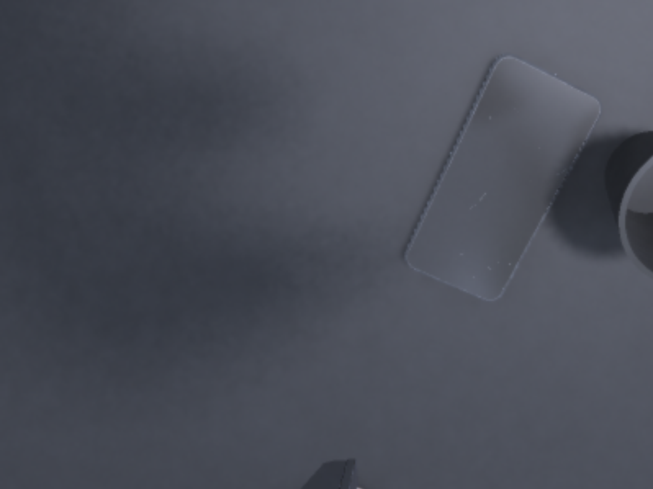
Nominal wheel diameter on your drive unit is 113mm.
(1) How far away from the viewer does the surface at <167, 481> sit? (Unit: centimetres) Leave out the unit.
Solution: 48.4
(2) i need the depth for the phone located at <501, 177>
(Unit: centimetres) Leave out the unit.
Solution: 34
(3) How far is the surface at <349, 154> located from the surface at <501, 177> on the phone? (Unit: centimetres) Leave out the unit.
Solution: 9.2
